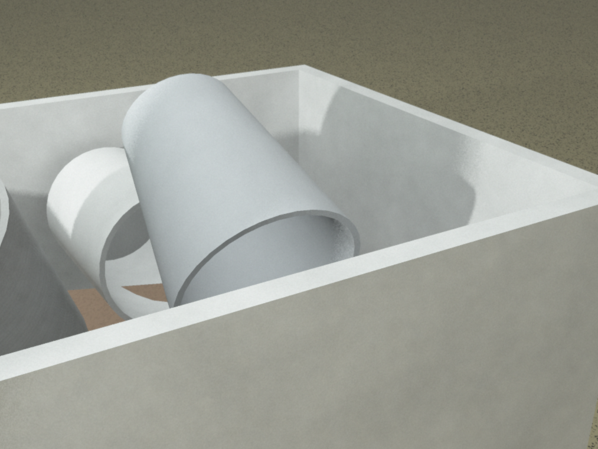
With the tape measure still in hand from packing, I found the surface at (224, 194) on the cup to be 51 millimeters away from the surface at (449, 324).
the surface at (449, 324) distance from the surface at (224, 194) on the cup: 51 millimeters
